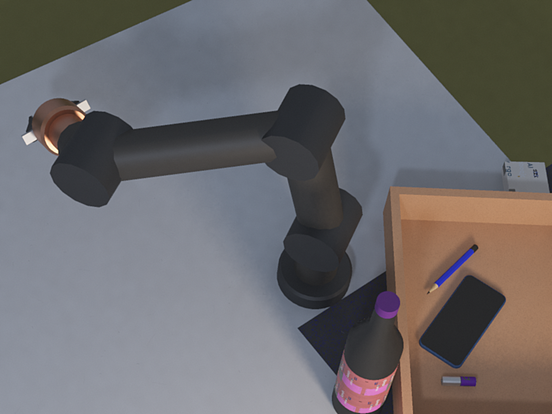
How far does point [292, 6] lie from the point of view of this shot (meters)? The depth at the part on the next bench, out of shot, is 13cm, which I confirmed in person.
2.21 m
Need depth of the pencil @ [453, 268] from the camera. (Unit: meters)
1.92 m
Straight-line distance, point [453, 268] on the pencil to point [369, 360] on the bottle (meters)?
0.36 m
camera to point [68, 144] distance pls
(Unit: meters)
1.61 m
